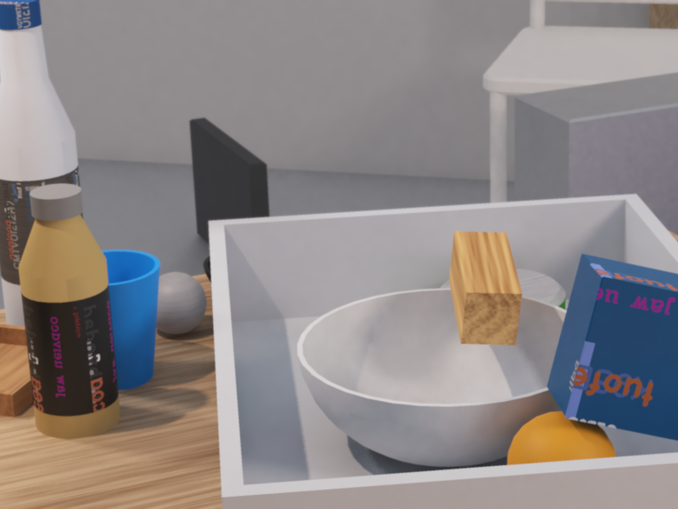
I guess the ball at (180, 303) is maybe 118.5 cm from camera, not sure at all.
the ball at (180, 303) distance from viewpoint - 111.3 cm
